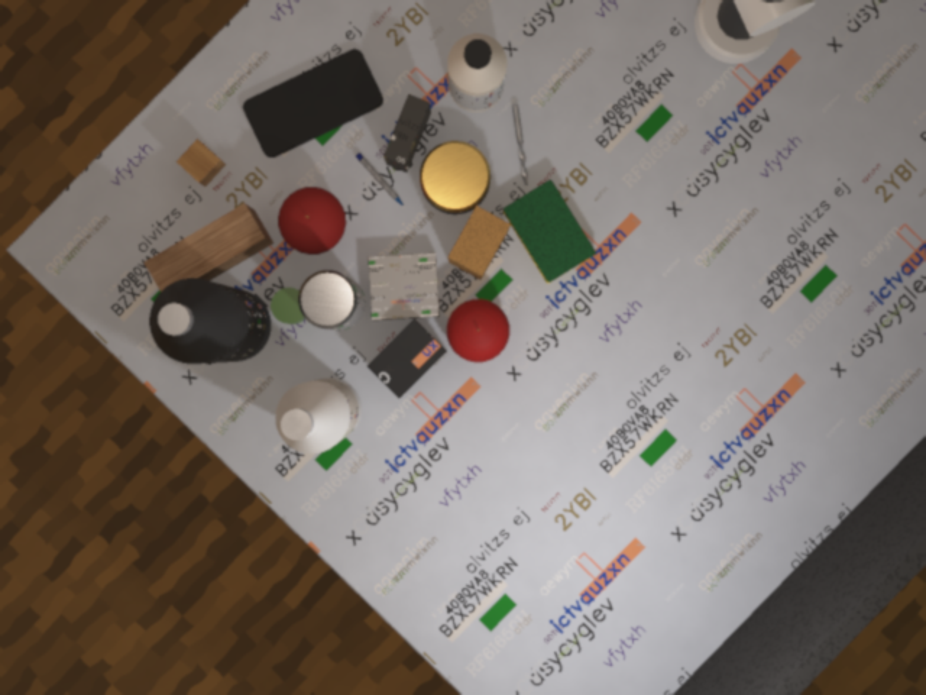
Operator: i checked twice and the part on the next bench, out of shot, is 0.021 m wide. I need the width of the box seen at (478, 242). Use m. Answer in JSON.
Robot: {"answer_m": 0.04}
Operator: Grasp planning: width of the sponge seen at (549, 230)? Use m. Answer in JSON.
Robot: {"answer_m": 0.07}
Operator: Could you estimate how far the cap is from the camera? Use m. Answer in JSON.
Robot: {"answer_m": 1.43}
